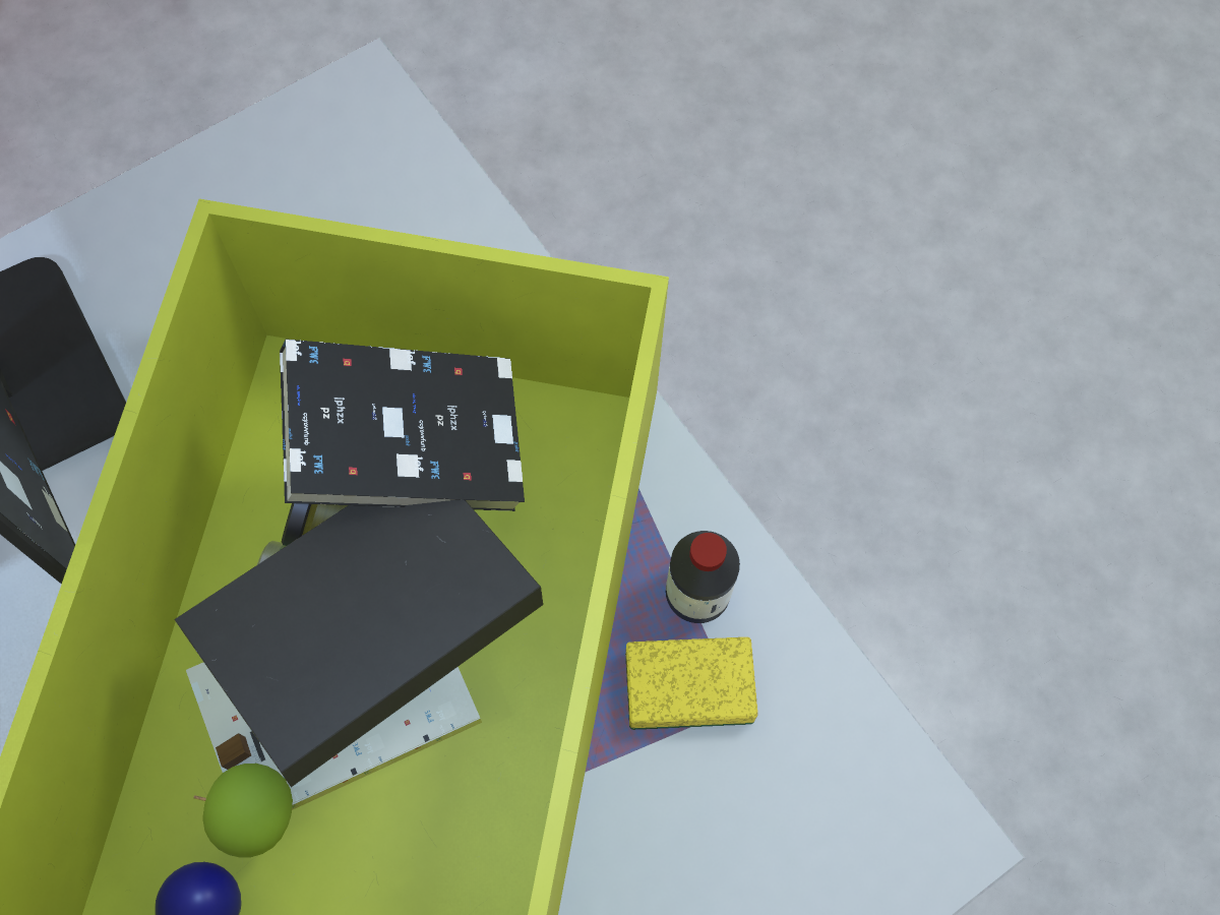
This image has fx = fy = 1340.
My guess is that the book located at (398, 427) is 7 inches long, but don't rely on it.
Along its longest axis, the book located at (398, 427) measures 8 inches.
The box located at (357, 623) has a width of 6 inches.
